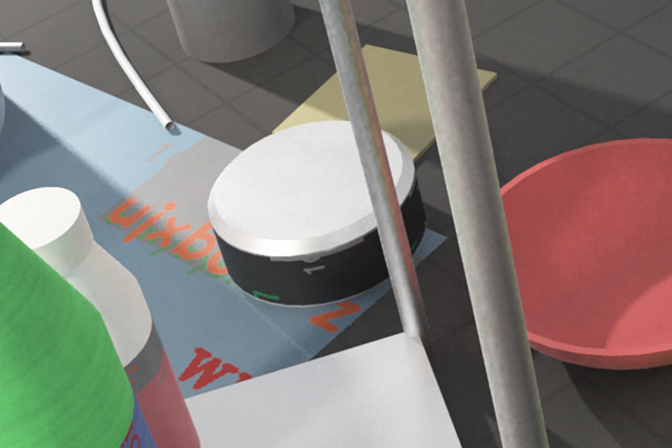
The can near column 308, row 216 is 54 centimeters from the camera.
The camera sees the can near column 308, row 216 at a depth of 54 centimeters.
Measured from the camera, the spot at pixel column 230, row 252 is 54.9 centimeters away.
